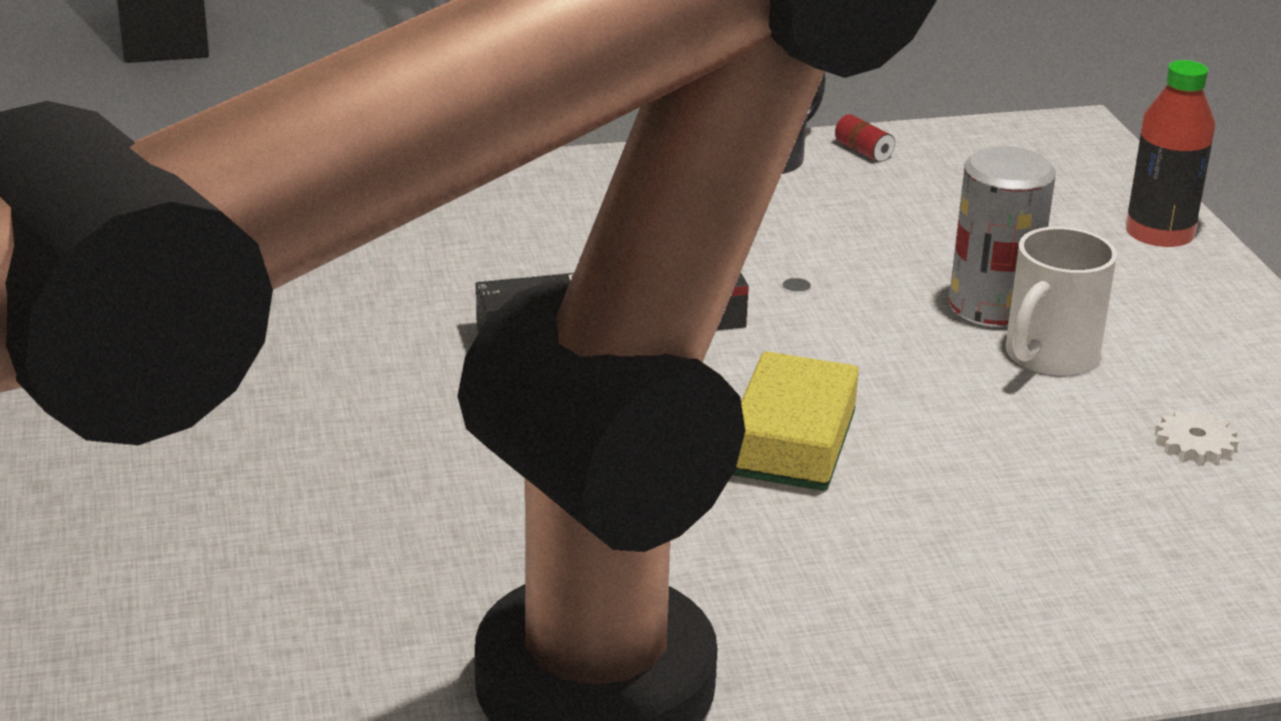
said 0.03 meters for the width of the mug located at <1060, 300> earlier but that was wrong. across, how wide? Roughly 0.07 meters.
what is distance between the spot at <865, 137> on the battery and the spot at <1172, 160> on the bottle Roughly 0.27 meters.
